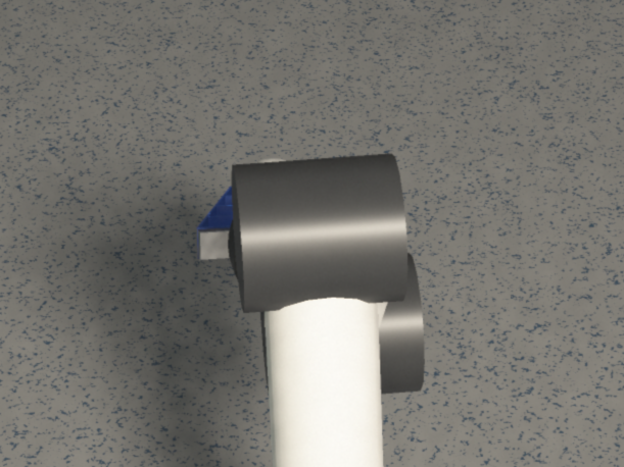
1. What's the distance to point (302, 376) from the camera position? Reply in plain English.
The camera sees point (302, 376) at a depth of 1215mm.
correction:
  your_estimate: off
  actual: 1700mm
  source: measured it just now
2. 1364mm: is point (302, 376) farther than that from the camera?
Yes
